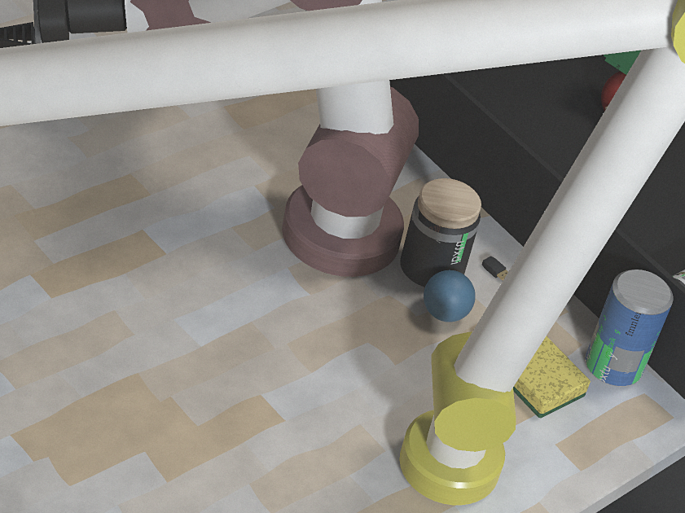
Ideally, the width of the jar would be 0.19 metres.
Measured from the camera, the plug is 1.89 metres away.
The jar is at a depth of 1.79 metres.
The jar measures 0.07 metres across.
